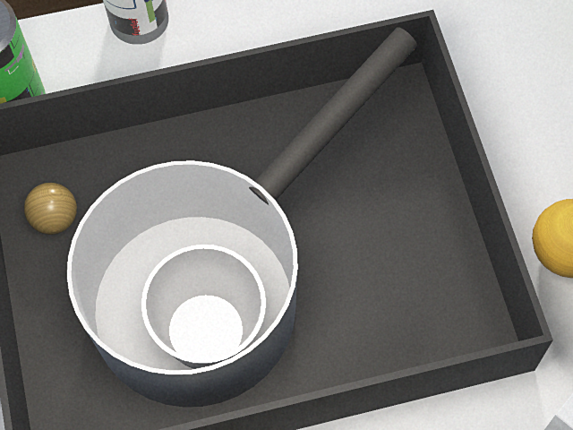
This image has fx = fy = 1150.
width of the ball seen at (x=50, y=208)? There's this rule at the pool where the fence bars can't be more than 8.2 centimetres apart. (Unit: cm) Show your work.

Depth ≈ 94.0 cm
Edges: (24, 208), (76, 208)
Span in pixels = 76 − 24 = 52 px
Real span = depth × span in pixels ÷ focal length = 94.0 × 52 ÷ 1150 = 4.3 cm
